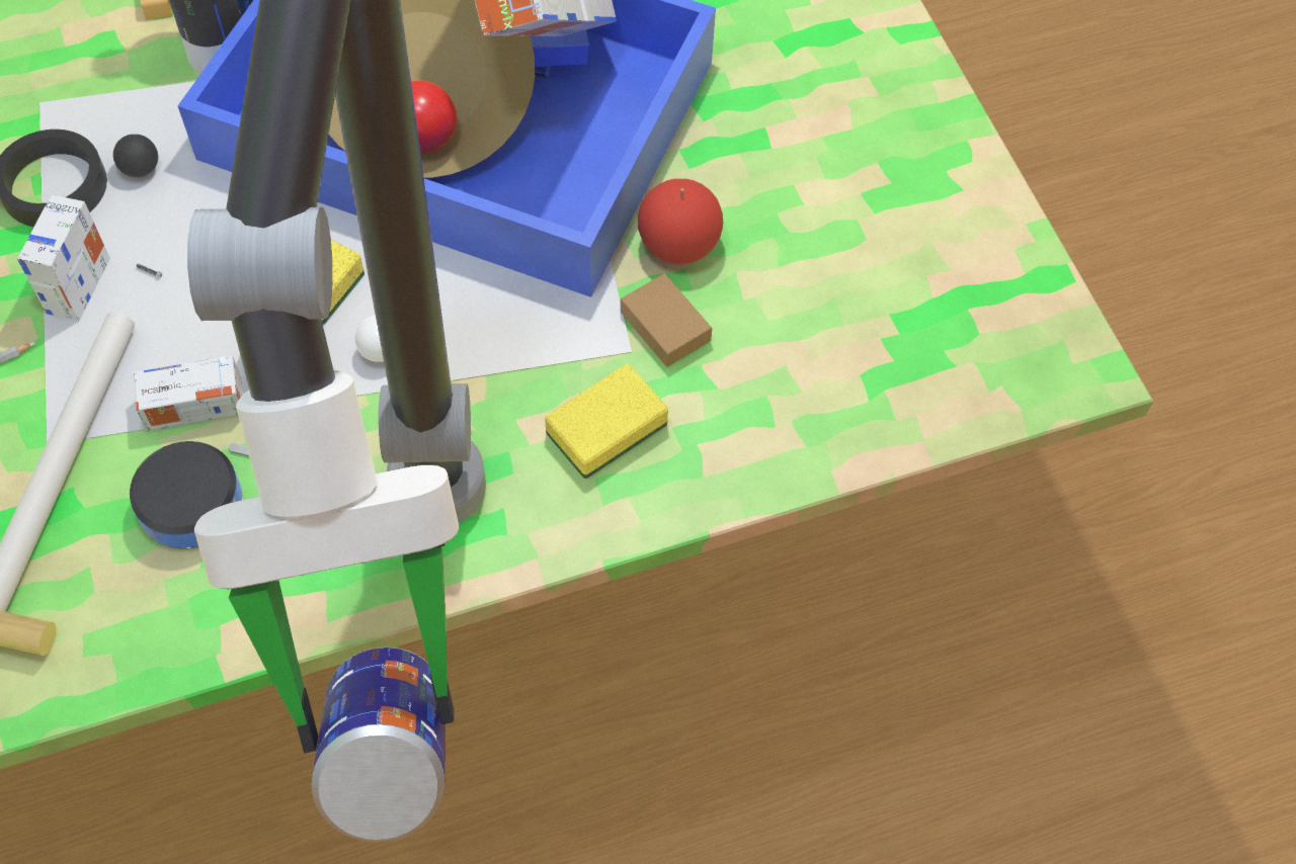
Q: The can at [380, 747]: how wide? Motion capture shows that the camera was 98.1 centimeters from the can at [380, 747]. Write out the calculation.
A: Distance ≈ 98.1 cm (your figure)
Edge pixels: (317, 744), (444, 744)
Apparent size = 444 − 317 = 127 px
Focal length ≈ 1630 px
Real size = distance × apparent size ÷ focal length = 98.1 × 127 ÷ 1630 = 7.6 cm
